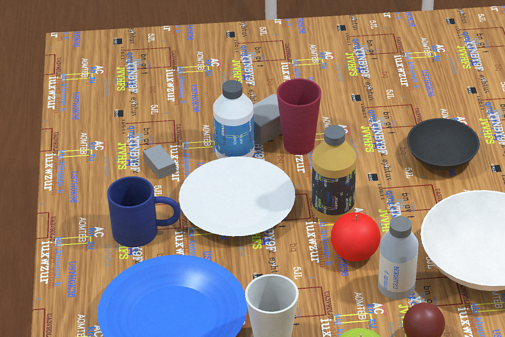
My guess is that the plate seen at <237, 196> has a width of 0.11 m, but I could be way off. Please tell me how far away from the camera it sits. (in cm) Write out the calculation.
True size ≈ 17.1 cm
Edge pixels: (179, 196), (294, 196)
Apparent size = 294 - 179 = 115 px
Focal length ≈ 1390 px
Depth = focal length × true size / apparent size = 1390 × 17.1 / 115 = 206.7 cm
